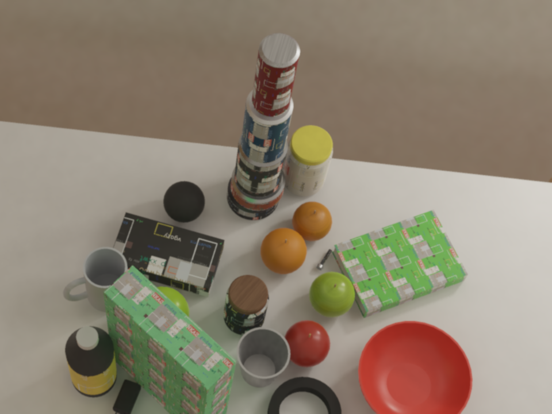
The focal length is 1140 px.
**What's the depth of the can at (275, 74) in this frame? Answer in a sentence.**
The can at (275, 74) sits 1.48 meters from the camera.

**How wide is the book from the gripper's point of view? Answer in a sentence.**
The book has a width of 0.17 meters.

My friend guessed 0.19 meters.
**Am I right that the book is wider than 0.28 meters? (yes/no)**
no

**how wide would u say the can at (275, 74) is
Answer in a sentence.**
For the can at (275, 74), the width is 0.05 meters.

